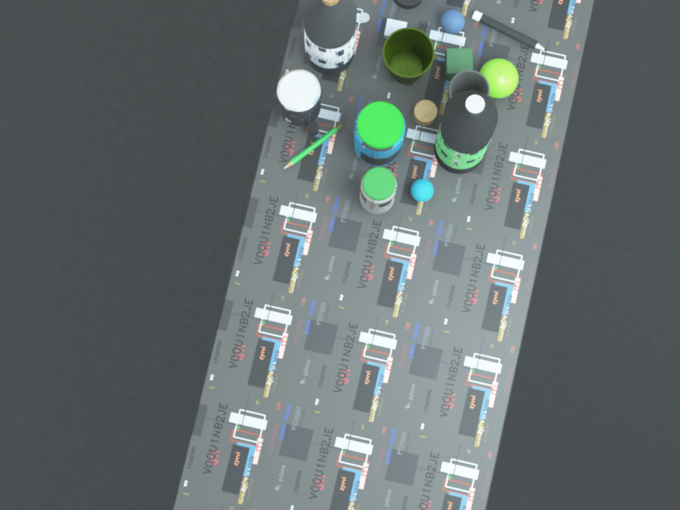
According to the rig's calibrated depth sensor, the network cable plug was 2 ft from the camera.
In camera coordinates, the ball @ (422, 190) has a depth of 9 ft.
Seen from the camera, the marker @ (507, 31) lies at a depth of 9 ft.
